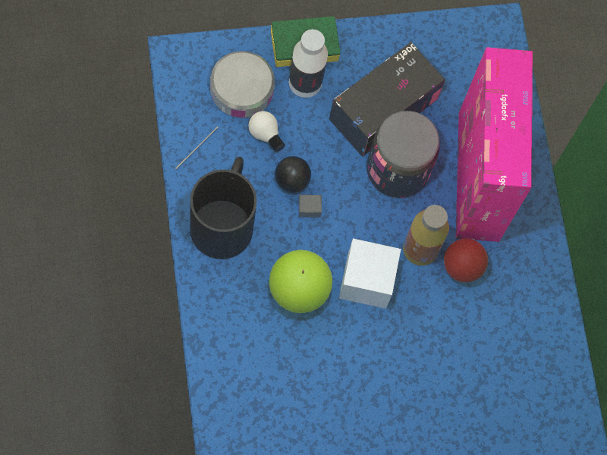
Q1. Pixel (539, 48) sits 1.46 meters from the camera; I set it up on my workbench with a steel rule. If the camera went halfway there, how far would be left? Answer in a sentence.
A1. It works out to 0.73 meters.

